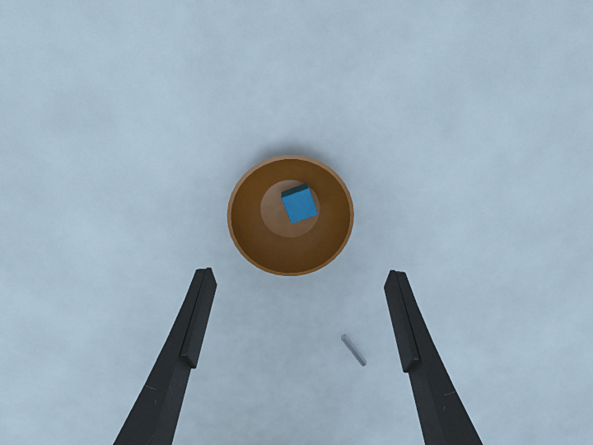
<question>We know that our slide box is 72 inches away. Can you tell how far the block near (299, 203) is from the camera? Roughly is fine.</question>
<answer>9 inches</answer>
